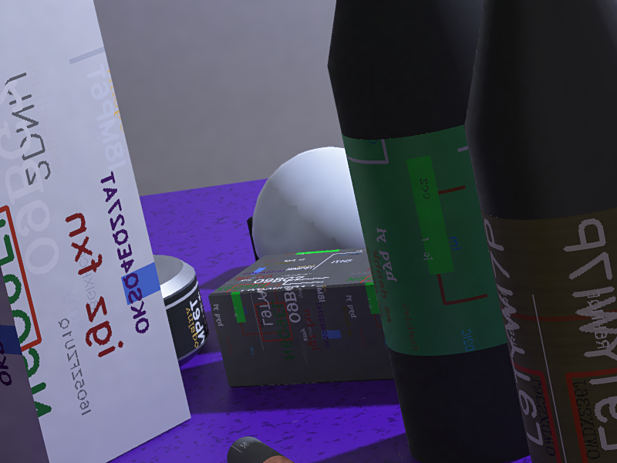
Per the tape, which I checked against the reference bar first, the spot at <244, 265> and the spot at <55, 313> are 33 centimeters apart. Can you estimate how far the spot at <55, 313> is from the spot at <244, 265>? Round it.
33 centimeters.
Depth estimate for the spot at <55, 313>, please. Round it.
116 centimeters.
